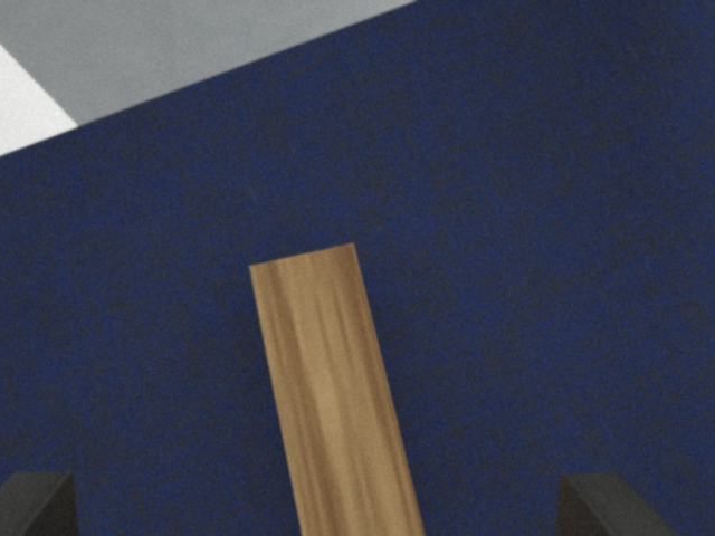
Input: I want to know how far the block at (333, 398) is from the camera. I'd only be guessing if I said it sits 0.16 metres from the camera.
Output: 0.174 metres
